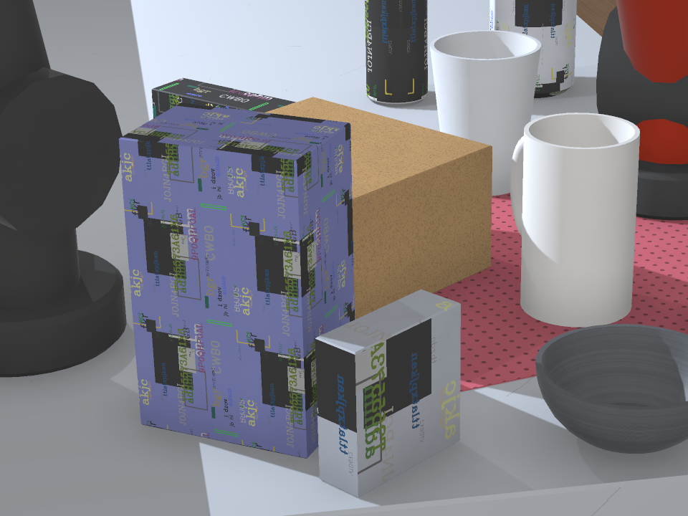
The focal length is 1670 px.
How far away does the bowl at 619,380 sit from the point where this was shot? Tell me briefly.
About 92.2 centimetres.

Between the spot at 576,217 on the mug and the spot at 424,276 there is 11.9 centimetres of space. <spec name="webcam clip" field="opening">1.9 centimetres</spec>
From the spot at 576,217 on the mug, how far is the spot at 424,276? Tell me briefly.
11.9 centimetres, as you mentioned.

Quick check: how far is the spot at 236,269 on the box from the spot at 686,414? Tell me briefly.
I get 24.7 centimetres.

